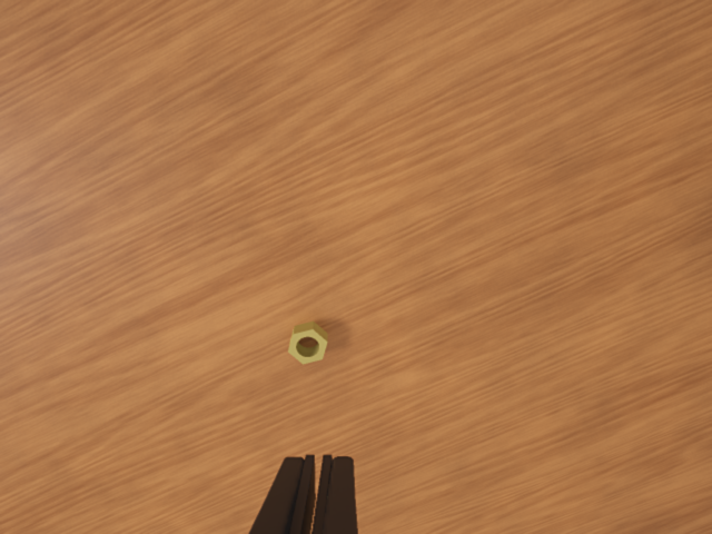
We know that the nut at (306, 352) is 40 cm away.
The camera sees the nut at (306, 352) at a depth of 40 cm.
